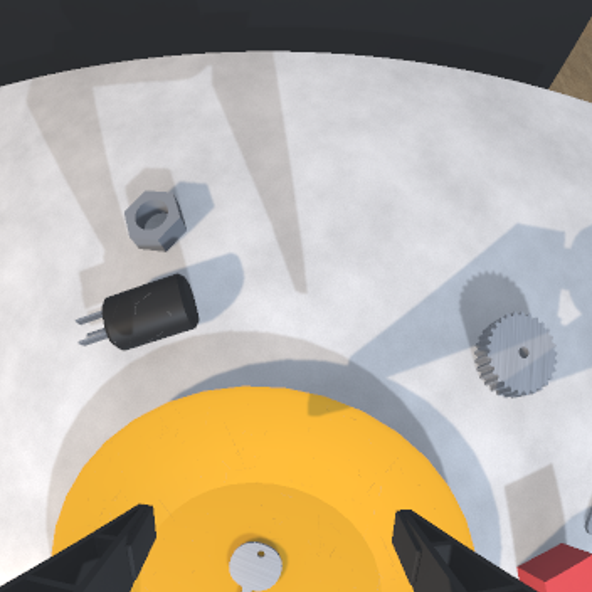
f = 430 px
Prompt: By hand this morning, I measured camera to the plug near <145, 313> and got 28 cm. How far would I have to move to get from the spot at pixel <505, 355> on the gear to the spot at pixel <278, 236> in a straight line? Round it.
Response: 20 cm

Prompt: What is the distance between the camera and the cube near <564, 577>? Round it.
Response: 21 cm

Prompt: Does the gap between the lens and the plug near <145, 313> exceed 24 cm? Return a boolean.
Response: true

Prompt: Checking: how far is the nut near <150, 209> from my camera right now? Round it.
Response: 34 cm

